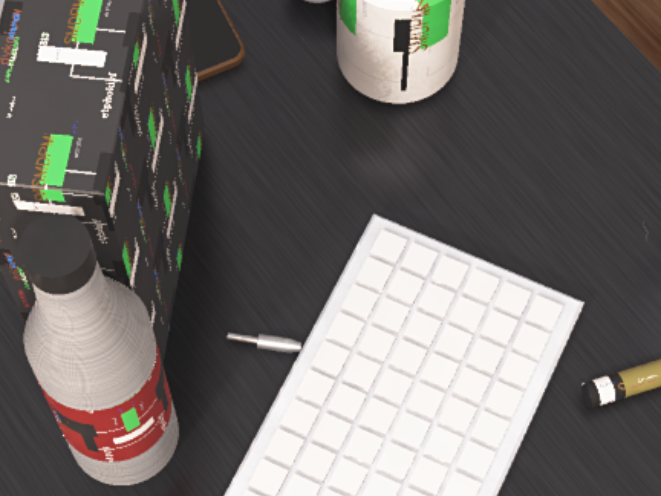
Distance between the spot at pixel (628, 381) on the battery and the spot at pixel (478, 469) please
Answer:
about 3.9 inches
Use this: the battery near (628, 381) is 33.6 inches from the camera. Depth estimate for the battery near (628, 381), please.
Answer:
33.6 inches
